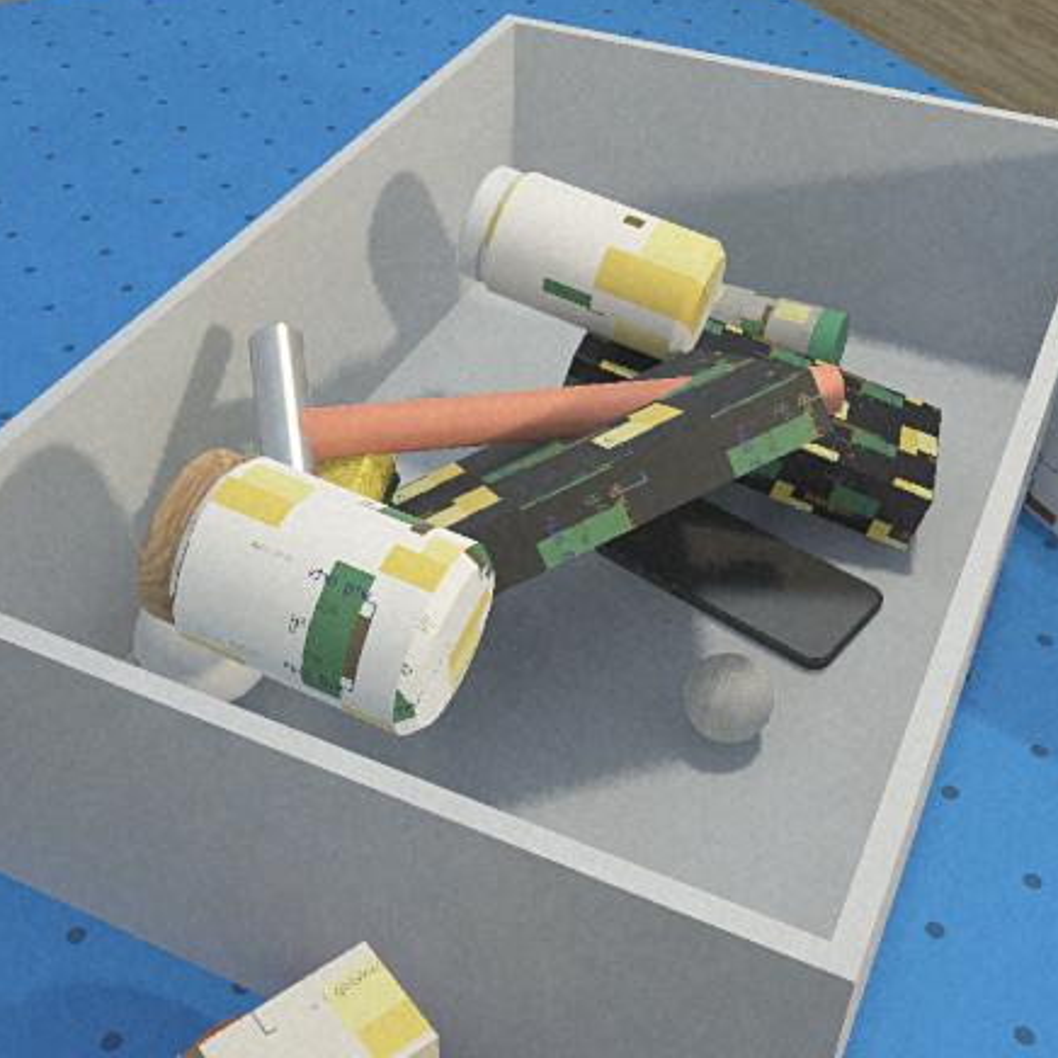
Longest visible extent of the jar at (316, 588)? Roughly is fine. Along its longest axis, the jar at (316, 588) measures 13 cm.
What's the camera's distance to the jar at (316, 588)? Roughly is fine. The depth of the jar at (316, 588) is 54 cm.
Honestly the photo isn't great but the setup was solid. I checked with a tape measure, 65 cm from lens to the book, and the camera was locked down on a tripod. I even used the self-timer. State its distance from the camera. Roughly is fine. The camera sees the book at a depth of 65 cm.
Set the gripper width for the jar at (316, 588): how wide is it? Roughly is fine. The width across the jar at (316, 588) works out to 8 cm.
